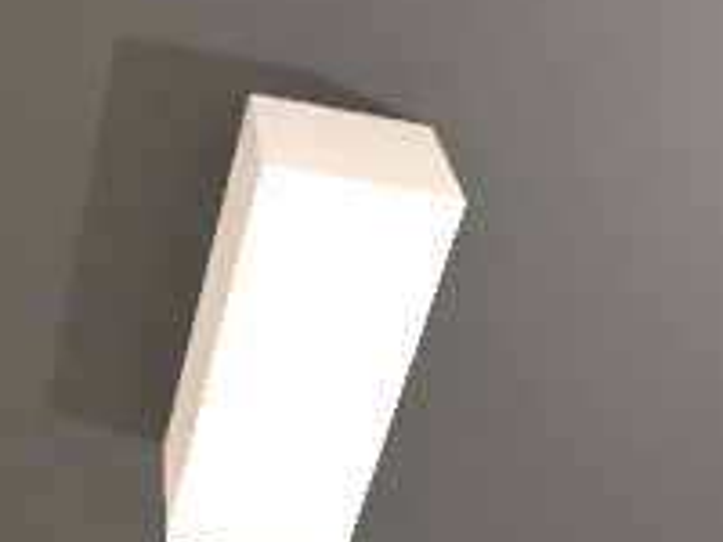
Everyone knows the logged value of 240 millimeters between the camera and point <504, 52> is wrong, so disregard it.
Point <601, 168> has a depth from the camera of 204 millimeters.
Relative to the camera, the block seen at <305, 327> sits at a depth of 181 millimeters.
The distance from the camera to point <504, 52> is 194 millimeters.
